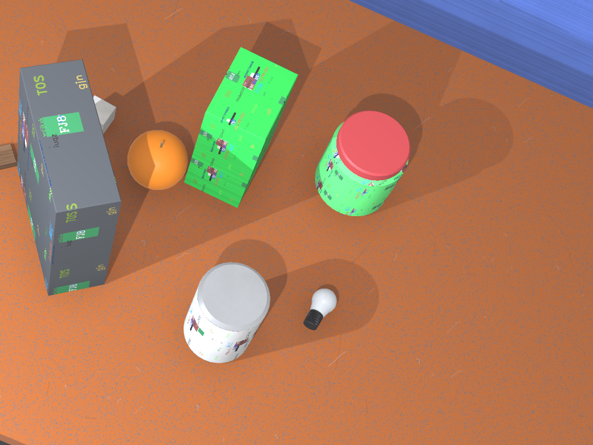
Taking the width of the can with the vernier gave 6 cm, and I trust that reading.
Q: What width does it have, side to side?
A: 6 cm
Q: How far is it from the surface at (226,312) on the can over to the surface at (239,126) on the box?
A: 15.9 cm
